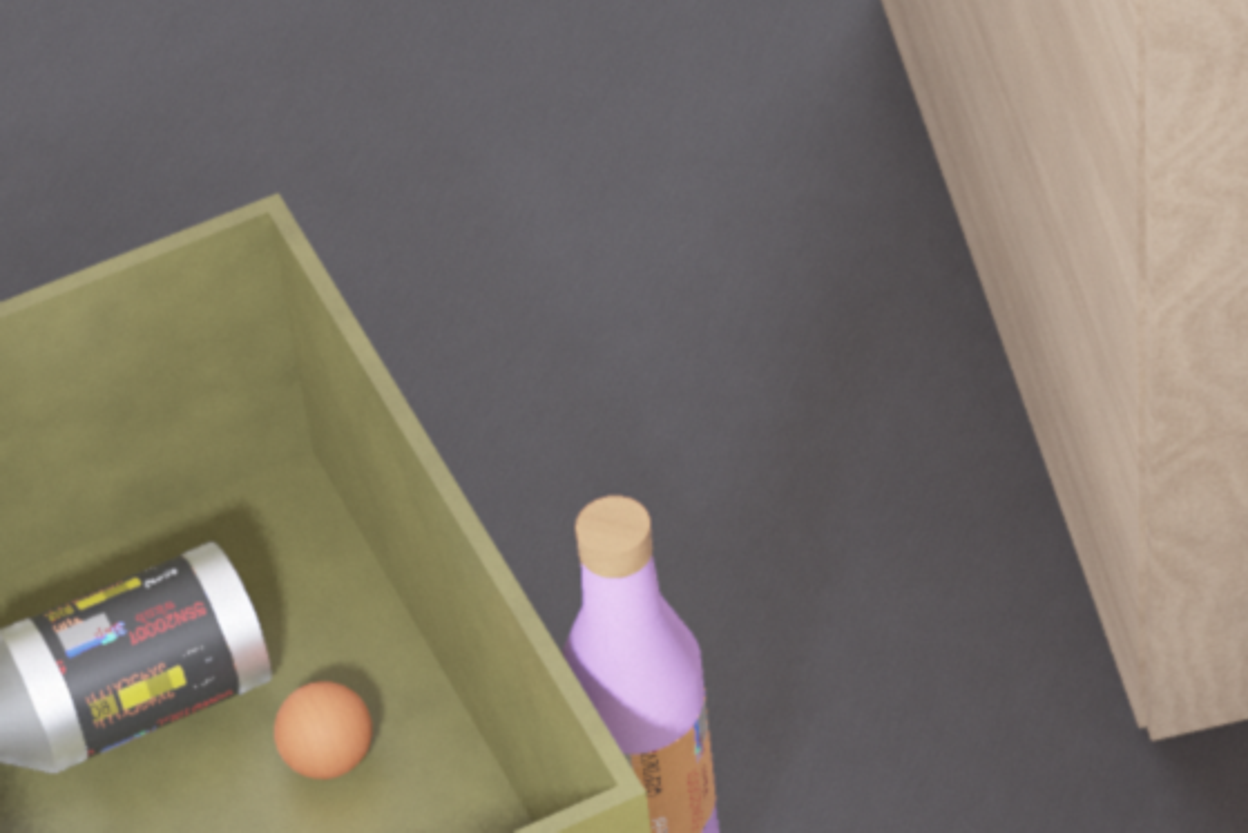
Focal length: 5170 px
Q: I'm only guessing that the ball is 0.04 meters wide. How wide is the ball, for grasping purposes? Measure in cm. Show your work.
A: Distance from the camera: about 228.9 cm
Opposite edges: (280, 751), (364, 709)
Size in pixels = sqrt((364 - 280)^2 + (751 - 709)^2) = 94 px
Physical size = distance from the camera * size in pixels / focal length = 228.9 * 94 / 5170 = 4.2 cm
